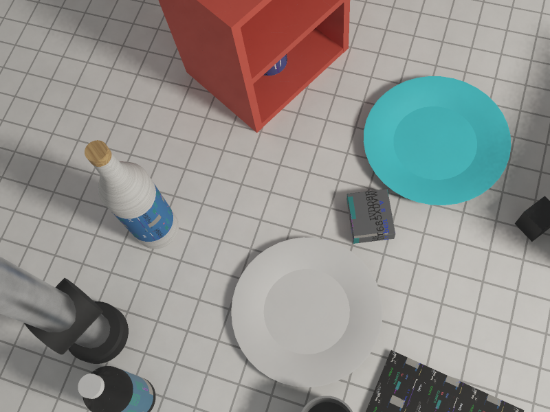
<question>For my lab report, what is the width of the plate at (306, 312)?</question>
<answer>23.7 centimeters</answer>
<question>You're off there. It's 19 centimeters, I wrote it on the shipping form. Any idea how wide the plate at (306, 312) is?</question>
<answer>19 centimeters</answer>
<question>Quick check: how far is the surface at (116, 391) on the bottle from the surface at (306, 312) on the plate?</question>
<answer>25.8 centimeters</answer>
